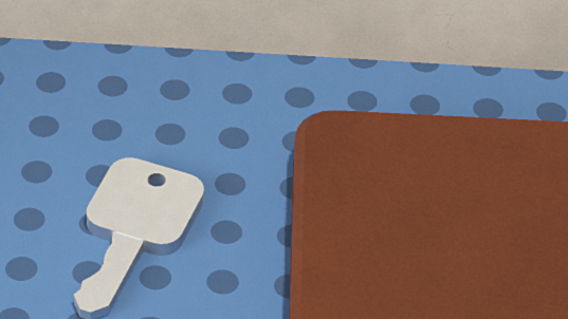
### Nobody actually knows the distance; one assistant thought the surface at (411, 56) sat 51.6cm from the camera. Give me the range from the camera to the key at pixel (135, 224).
46.9cm.

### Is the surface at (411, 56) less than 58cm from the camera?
Nope.

